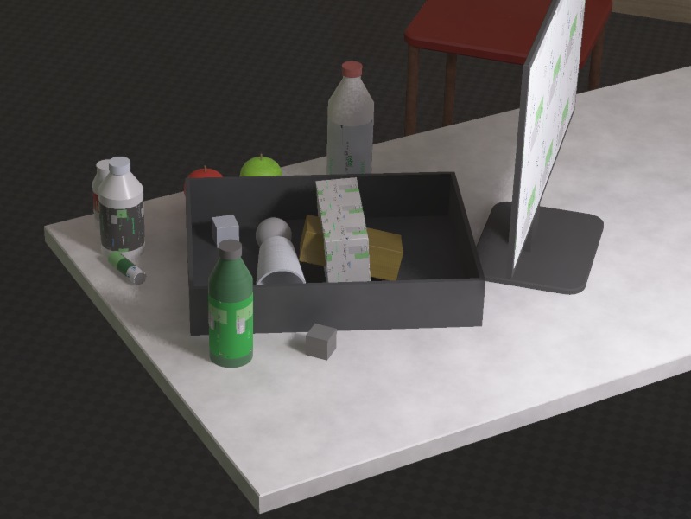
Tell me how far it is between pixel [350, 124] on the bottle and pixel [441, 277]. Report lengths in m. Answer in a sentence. Taking depth into account, pixel [350, 124] on the bottle and pixel [441, 277] are 0.29 m apart.
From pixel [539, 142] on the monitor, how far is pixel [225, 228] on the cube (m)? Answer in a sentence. The vector from pixel [539, 142] on the monitor to pixel [225, 228] on the cube has a length of 0.49 m.
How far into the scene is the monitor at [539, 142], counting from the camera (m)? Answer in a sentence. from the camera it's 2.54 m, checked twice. Seen from the camera, the monitor at [539, 142] lies at a depth of 2.54 m.
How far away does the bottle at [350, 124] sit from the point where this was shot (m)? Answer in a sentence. The range from the camera to the bottle at [350, 124] is 2.8 m.
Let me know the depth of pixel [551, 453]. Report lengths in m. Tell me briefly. The scene depth at pixel [551, 453] is 3.87 m.
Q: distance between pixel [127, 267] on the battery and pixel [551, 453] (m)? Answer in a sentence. The straight-line distance between pixel [127, 267] on the battery and pixel [551, 453] is 1.47 m.
